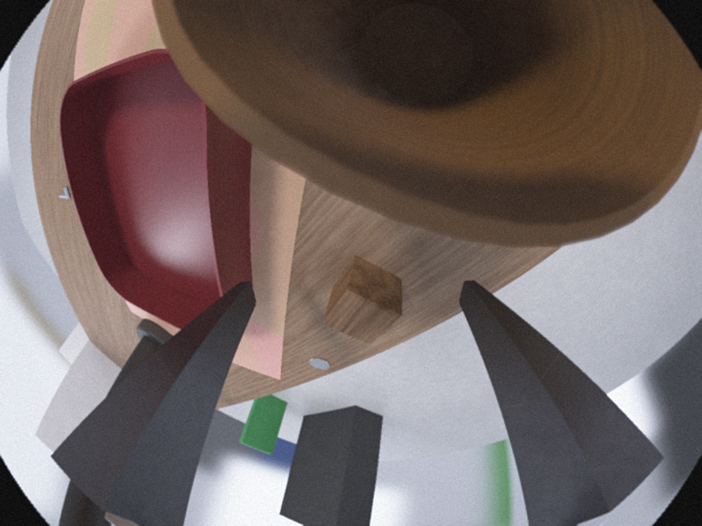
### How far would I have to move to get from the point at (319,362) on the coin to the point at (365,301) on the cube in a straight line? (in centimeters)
14.3

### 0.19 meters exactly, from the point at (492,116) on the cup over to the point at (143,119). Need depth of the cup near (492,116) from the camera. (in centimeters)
5.1

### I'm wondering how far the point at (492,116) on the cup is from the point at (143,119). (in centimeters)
19

